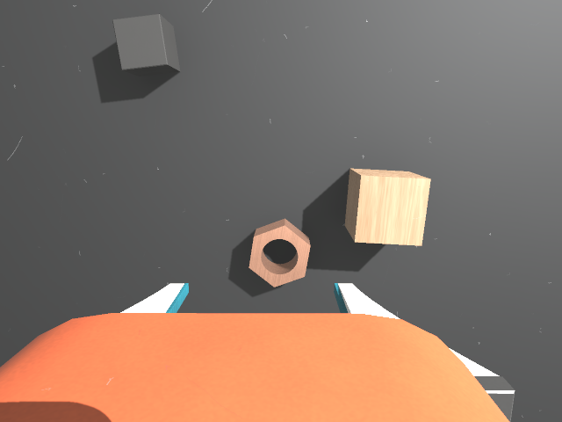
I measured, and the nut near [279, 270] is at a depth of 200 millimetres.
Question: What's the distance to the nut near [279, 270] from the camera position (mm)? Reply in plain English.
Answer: Using the given value, 200 millimetres.

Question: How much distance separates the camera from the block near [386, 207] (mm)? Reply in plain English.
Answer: That's 170 millimetres.

